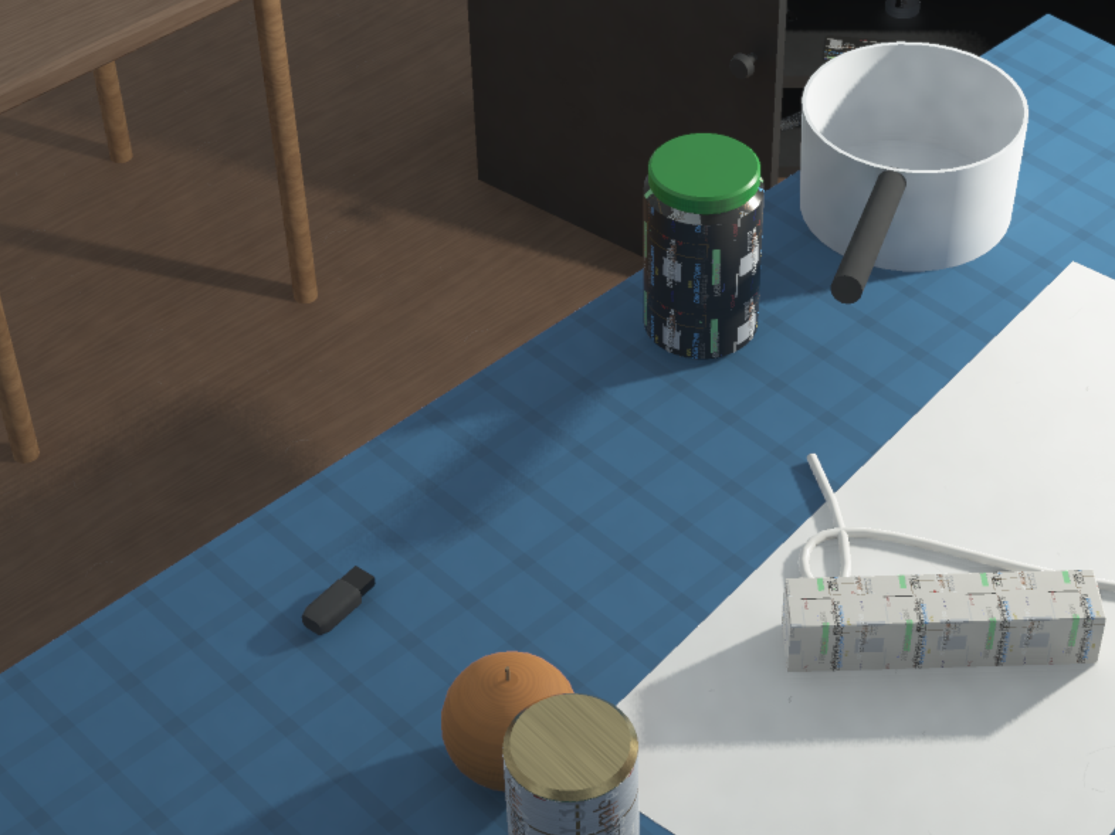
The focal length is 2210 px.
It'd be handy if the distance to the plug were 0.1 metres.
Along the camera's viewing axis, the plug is 1.4 metres out.
